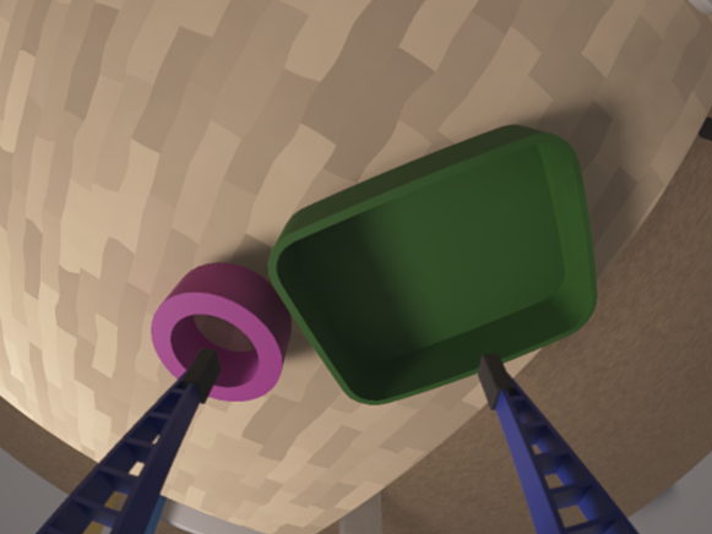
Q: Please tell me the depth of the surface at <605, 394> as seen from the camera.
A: It's roughly 158.6cm from the lens.
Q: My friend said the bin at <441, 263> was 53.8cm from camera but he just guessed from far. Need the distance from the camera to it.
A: Somewhere near 28cm.
